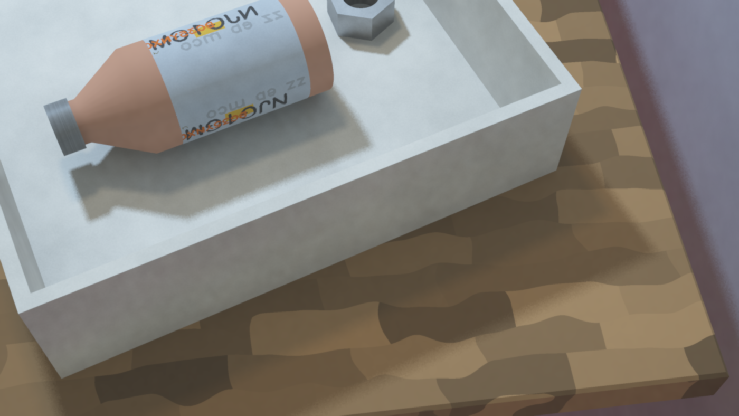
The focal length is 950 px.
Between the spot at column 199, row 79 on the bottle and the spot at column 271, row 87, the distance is 0.042 m.
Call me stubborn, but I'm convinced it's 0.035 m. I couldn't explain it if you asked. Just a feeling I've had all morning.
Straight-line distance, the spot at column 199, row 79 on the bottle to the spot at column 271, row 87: 0.042 m.
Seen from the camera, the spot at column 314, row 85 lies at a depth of 0.556 m.
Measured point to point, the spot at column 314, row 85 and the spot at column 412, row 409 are 0.195 m apart.
